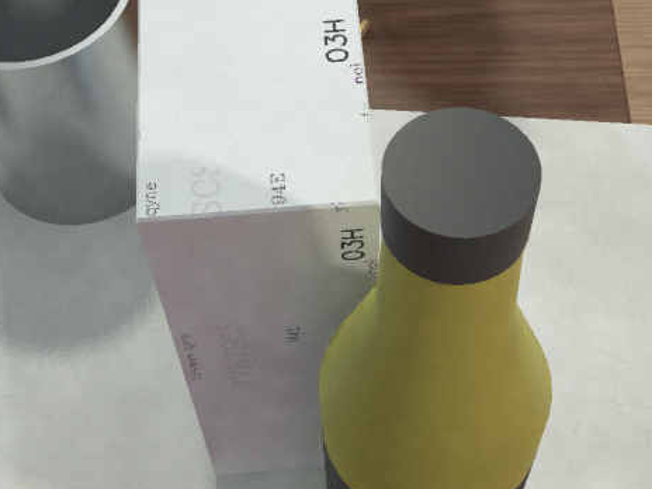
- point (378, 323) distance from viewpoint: 25.8 centimetres.
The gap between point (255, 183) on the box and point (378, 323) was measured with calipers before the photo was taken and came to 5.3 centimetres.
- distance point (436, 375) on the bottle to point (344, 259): 5.9 centimetres.
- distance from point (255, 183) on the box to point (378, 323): 5.3 centimetres.
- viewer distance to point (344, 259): 30.5 centimetres.
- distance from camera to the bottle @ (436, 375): 25.6 centimetres.
